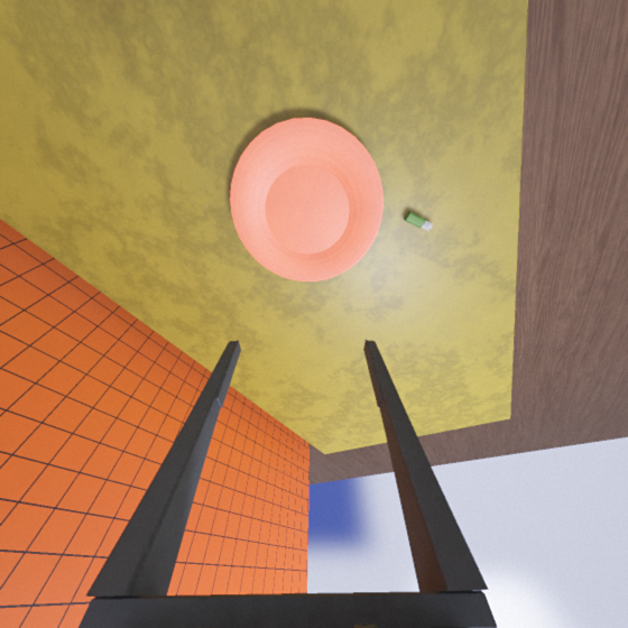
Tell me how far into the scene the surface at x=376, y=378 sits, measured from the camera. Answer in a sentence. The distance between the lens and the surface at x=376, y=378 is 113 millimeters.
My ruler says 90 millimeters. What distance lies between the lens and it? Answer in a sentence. The z-distance from the camera to the surface at x=376, y=378 is 90 millimeters.
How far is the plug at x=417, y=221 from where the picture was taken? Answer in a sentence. Along the camera's viewing axis, the plug at x=417, y=221 is 272 millimeters out.
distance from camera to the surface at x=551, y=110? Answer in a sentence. Along the camera's viewing axis, the surface at x=551, y=110 is 713 millimeters out.
